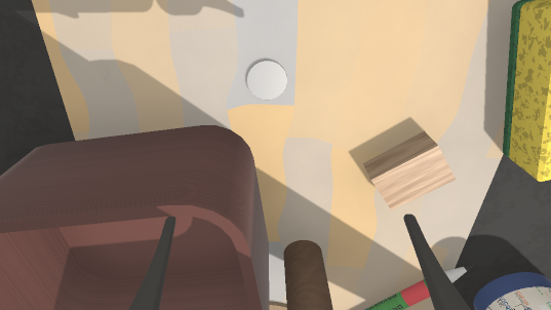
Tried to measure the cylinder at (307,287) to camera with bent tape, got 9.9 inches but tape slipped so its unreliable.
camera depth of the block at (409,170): 8.5 inches
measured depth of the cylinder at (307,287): 9.2 inches
